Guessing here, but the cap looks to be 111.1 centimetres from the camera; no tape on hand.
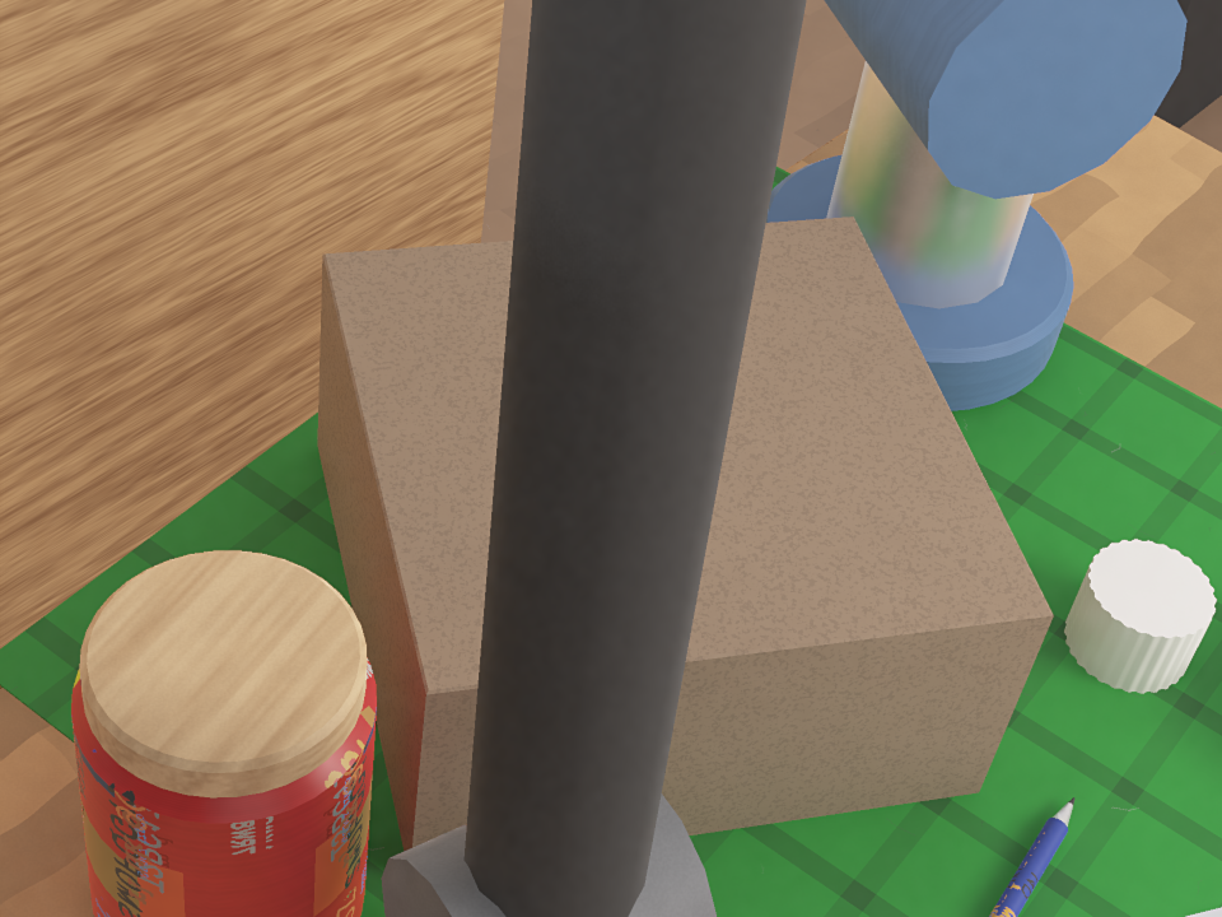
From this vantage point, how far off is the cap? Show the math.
Actual size ≈ 4.4 cm
Edges: (1081, 587), (1196, 645)
Size in the image = √((1196 - 1081)² + (645 - 587)²) = 129 px
Focal length ≈ 2080 px
Distance = focal length · actual size / size in the image = 2080 · 4.4 / 129 = 70.9 cm
